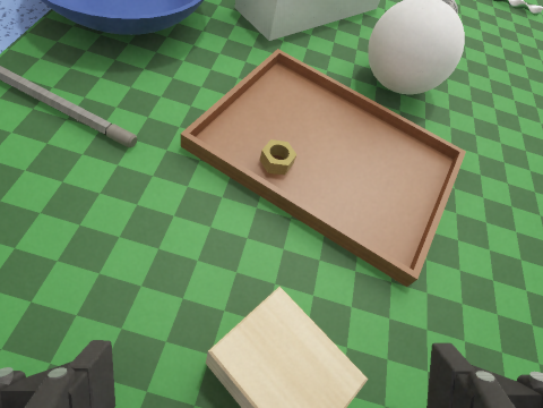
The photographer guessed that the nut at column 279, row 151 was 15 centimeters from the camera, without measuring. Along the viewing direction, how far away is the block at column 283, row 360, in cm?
12.7 centimetres
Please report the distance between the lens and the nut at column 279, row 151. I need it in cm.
20 centimetres
